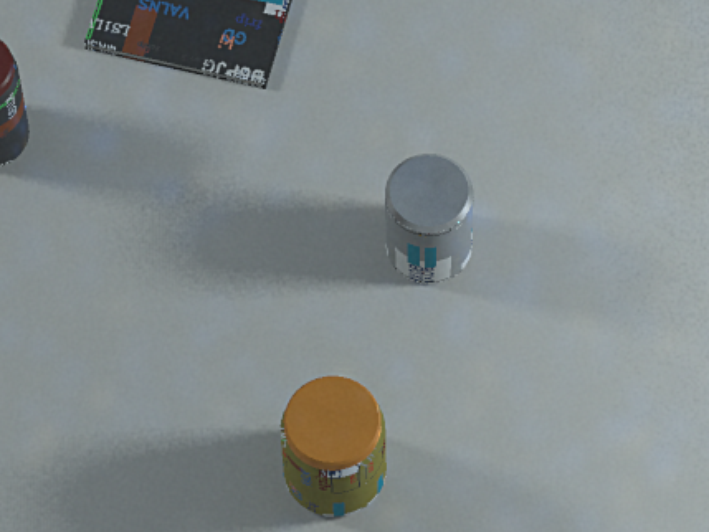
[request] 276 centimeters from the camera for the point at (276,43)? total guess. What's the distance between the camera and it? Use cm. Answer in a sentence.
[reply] Its depth is about 377 centimeters.
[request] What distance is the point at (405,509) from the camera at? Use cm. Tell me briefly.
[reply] Maybe 360 centimeters.
